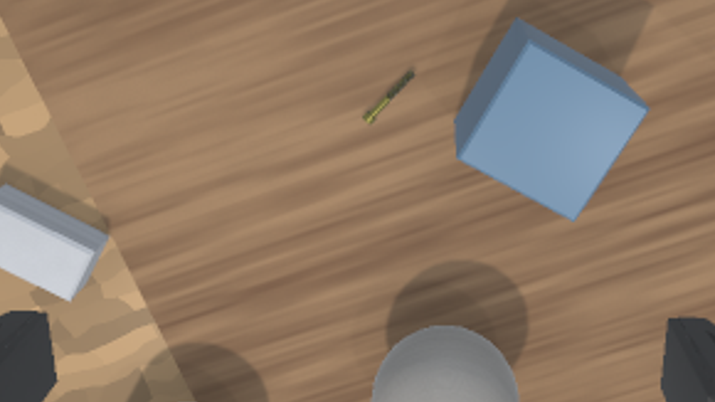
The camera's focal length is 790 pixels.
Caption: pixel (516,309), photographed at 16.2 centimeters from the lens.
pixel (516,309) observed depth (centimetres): 16.2
